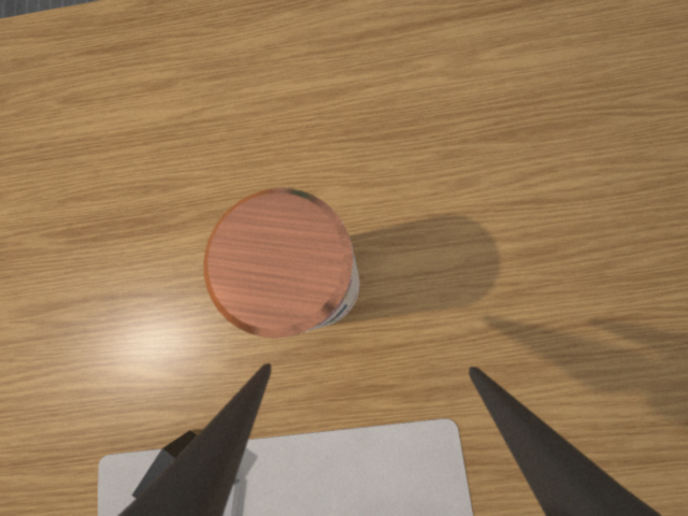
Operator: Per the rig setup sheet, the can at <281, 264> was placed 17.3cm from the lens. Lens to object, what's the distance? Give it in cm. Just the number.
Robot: 17.3
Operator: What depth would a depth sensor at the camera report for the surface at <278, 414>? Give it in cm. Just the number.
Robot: 31
